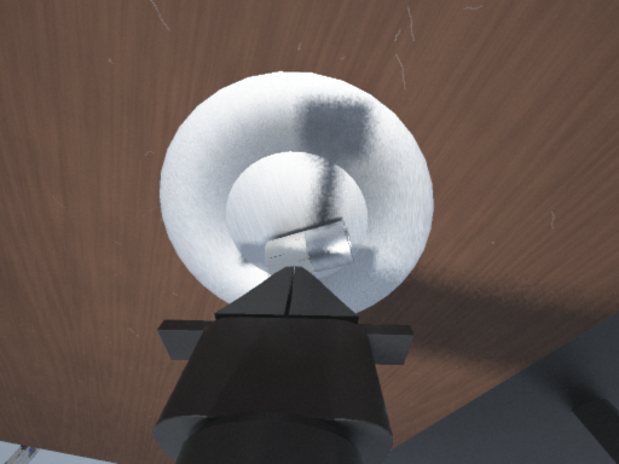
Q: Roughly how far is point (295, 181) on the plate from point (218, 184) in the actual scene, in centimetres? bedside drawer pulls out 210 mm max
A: 5.7 cm
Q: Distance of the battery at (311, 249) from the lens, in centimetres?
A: 15.3 cm
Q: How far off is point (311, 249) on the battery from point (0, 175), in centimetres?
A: 25.1 cm
